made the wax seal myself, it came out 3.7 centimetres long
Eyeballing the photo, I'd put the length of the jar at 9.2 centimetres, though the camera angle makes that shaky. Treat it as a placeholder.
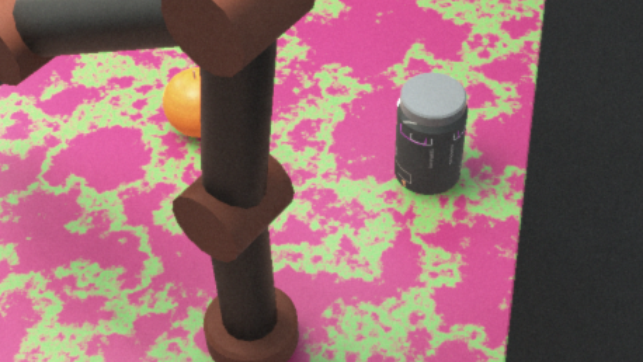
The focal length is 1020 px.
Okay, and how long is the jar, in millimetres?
about 125 millimeters
